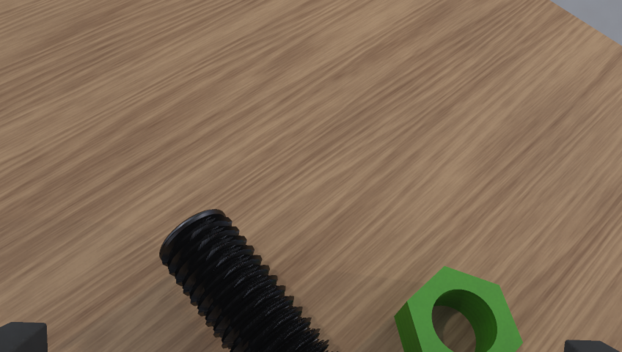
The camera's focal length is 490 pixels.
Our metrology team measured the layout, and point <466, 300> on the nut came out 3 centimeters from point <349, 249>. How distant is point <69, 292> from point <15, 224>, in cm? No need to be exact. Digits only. 2
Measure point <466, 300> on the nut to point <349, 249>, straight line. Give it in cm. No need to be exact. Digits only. 3
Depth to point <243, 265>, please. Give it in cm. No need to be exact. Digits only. 10
